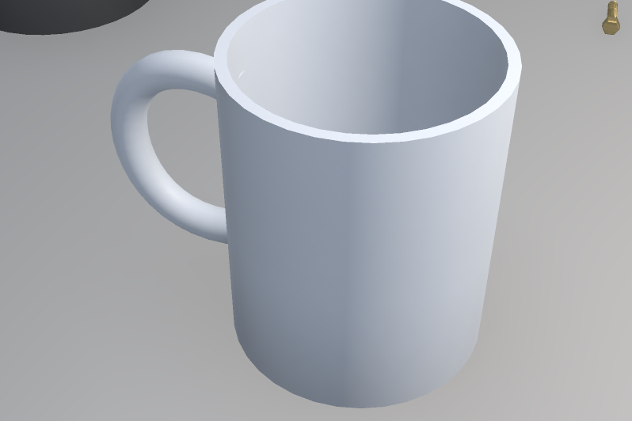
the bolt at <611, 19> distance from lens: 0.395 metres
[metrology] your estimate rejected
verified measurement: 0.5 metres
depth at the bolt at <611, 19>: 0.5 metres
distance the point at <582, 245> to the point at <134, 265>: 0.175 metres
